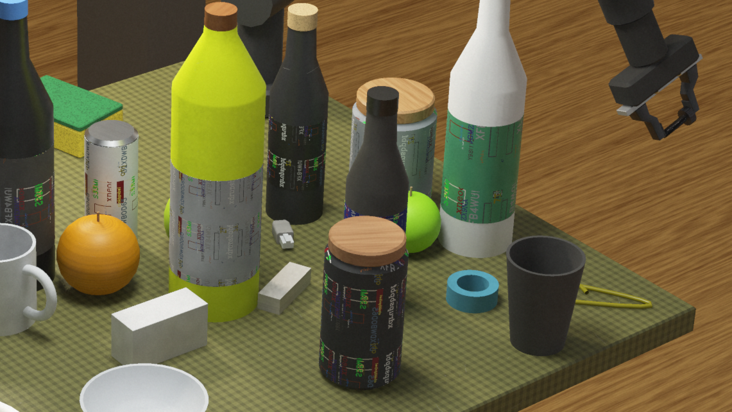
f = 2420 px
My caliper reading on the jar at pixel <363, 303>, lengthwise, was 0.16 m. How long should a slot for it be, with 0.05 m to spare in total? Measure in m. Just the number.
0.21
